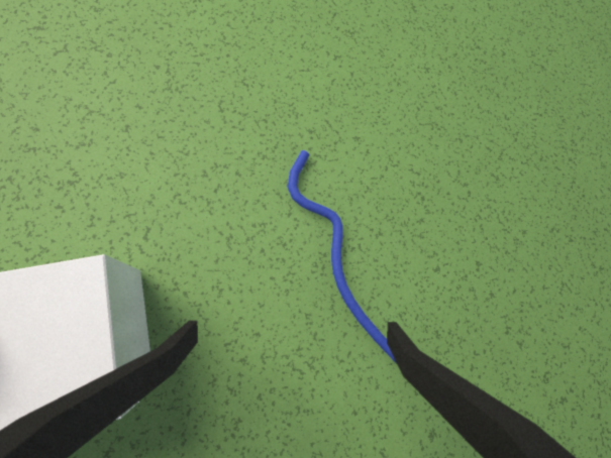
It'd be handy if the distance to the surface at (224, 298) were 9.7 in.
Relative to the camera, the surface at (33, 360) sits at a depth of 5.3 in.
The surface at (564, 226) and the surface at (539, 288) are 2.3 in apart.
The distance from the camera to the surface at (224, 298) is 8.4 in.
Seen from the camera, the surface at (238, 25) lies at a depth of 10.3 in.
